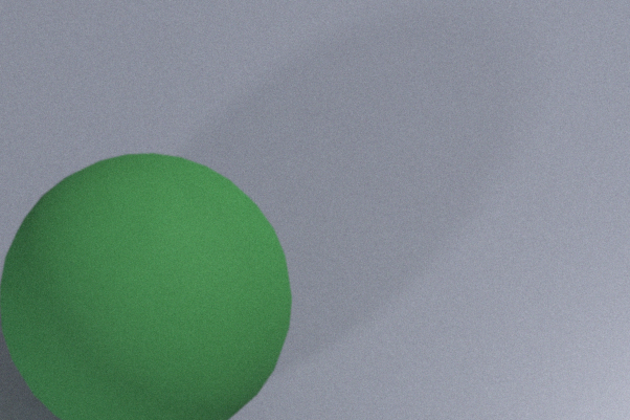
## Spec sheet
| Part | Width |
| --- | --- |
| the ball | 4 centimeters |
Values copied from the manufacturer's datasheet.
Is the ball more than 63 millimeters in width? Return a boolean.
False
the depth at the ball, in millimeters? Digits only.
238
